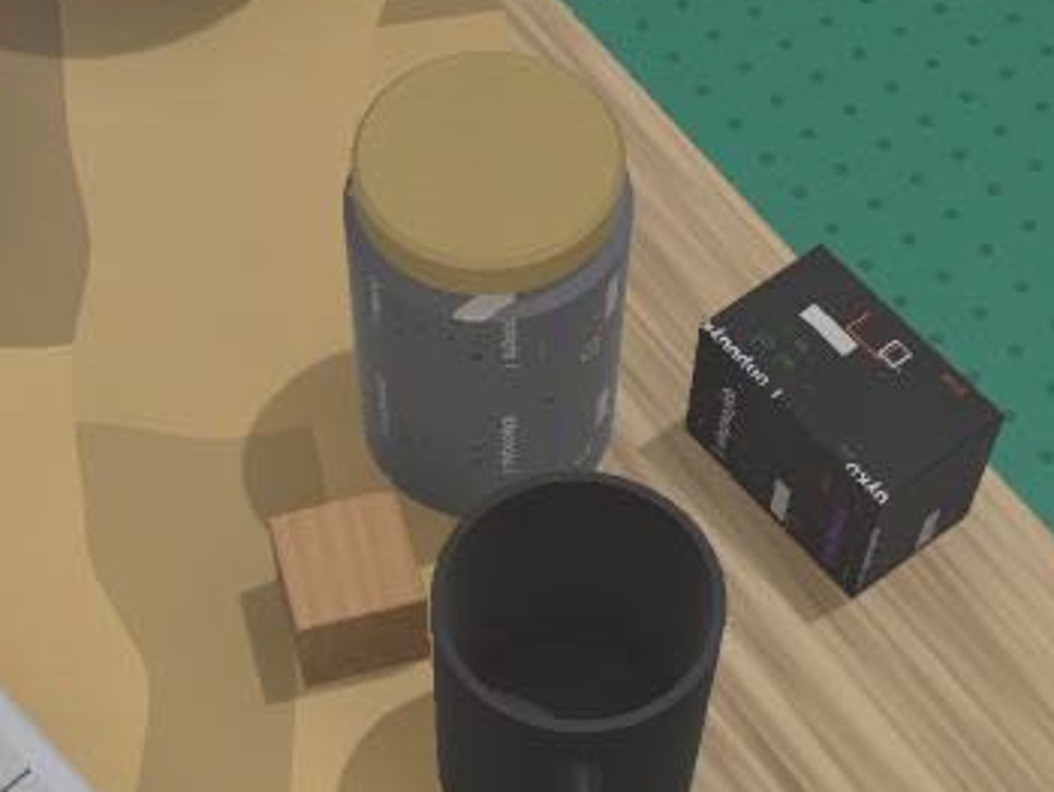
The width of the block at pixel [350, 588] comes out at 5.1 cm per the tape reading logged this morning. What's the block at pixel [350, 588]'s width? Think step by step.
Actual size ~ 5.1 cm (from the question)
No estimate is needed, so the answer is 5.1 cm.
